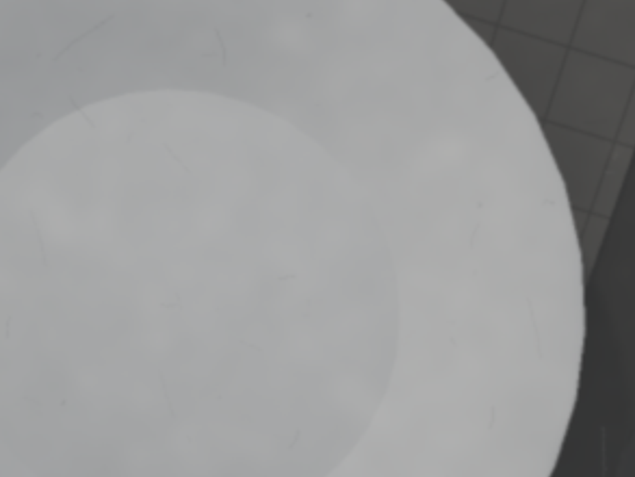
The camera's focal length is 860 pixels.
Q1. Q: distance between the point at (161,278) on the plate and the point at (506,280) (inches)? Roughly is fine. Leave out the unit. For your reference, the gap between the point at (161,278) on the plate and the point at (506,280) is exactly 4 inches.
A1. 4

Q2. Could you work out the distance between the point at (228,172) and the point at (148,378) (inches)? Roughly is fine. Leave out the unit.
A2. 3

